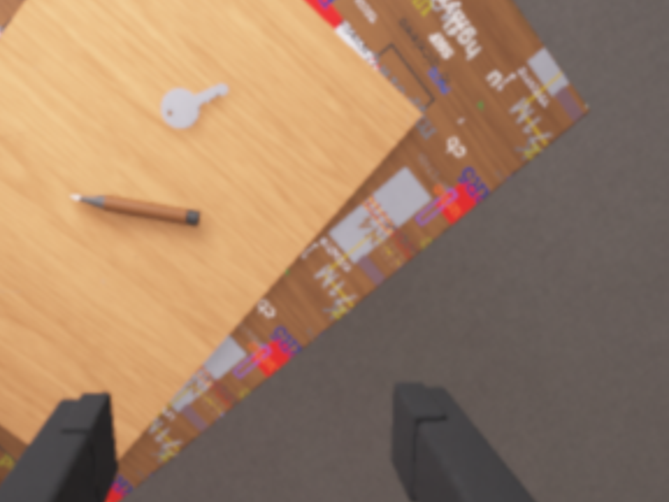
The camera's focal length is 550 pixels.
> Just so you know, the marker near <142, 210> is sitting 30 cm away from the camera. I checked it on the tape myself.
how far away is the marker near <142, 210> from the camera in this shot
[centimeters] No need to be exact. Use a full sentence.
The z-distance from the camera to the marker near <142, 210> is 30 cm.
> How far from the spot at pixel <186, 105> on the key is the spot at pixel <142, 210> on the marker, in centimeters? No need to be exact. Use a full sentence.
The distance from the spot at pixel <142, 210> on the marker to the spot at pixel <186, 105> on the key is 6 cm.
